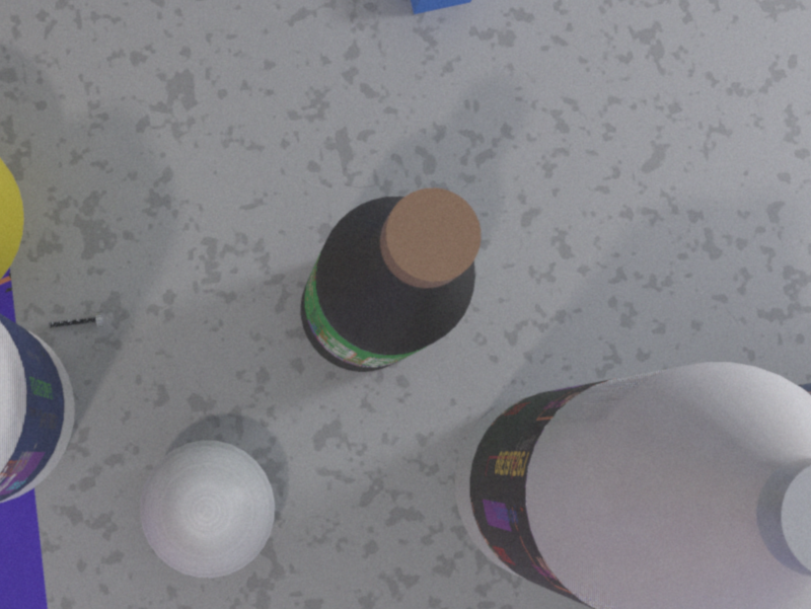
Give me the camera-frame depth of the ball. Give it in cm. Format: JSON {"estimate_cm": 57.7}
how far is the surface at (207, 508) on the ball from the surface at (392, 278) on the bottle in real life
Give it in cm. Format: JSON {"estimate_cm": 17.7}
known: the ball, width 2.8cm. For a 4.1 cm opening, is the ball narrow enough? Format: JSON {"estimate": true}
